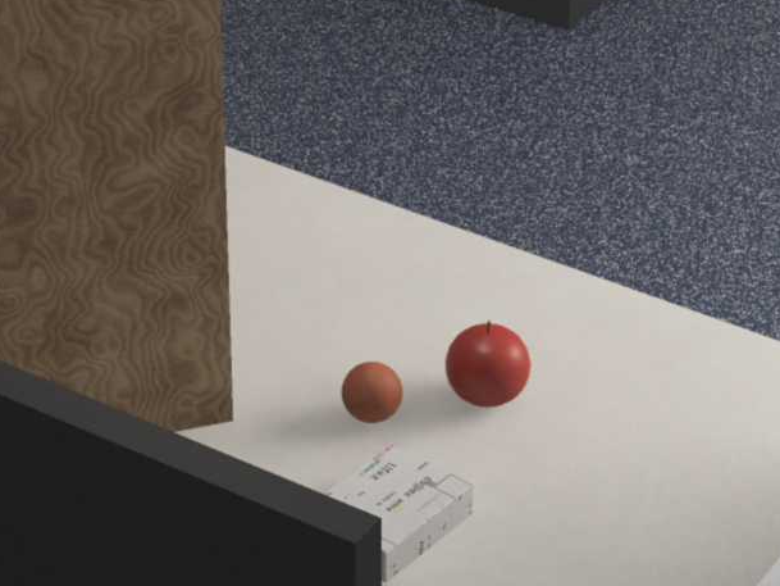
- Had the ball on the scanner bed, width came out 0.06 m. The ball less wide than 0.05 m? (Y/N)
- N.
